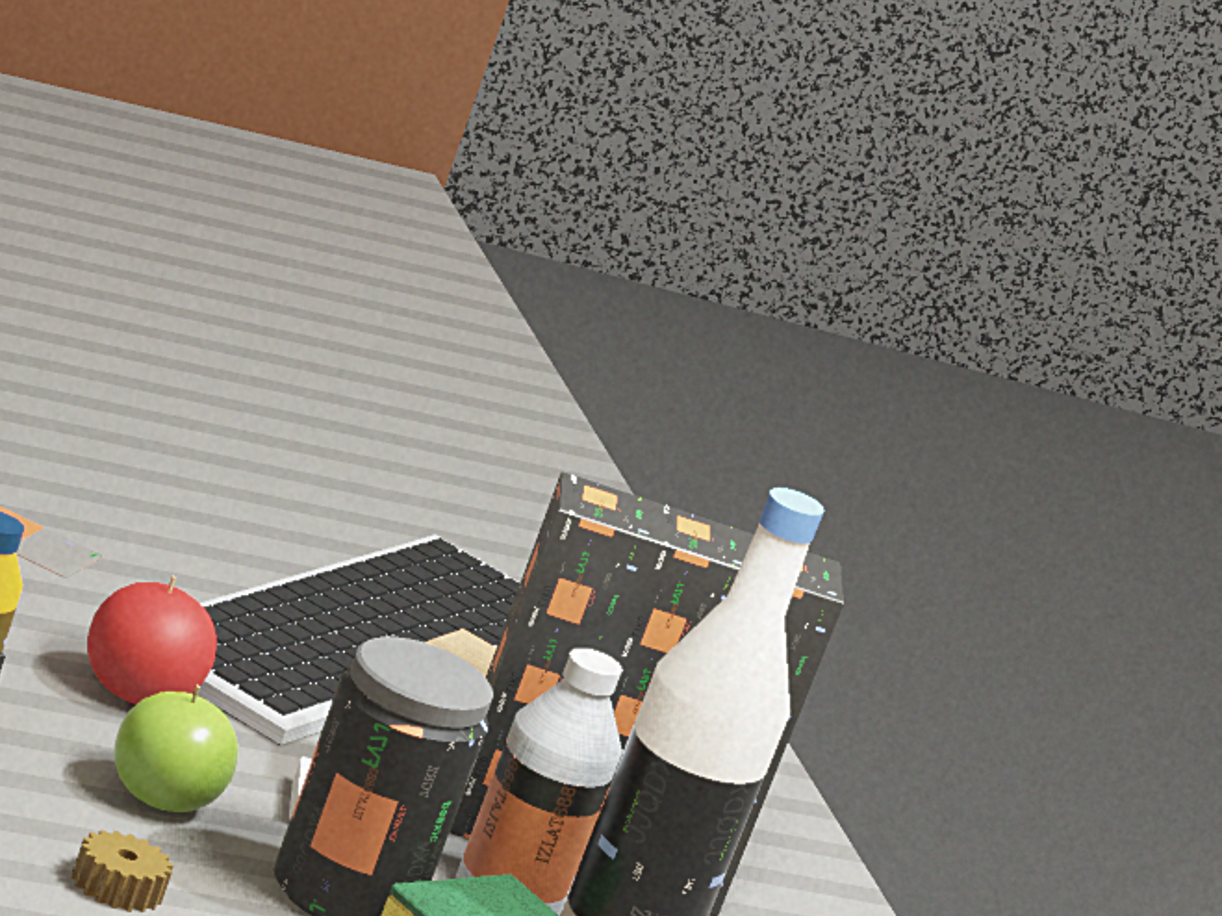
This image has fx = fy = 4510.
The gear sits 2.39 m from the camera.
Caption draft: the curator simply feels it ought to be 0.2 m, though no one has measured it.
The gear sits 2.39 m from the camera.
